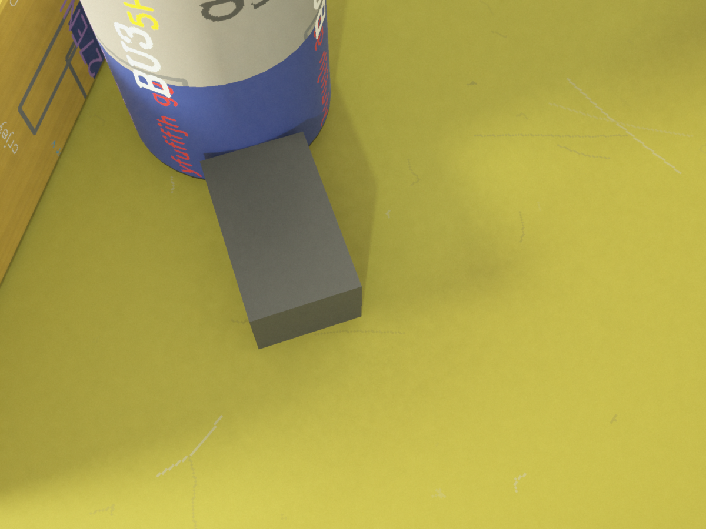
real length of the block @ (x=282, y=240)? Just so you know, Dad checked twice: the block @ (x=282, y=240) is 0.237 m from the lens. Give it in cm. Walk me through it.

Distance from the camera ≈ 23.7 cm (from the question)
Opposite edges: (256, 145), (313, 331)
Apparent size = √((313 - 256)² + (331 - 145)²) = 195 px
Focal length ≈ 810 px
Physical size = distance from the camera · apparent size / focal length = 23.7 · 195 / 810 = 5.7 cm
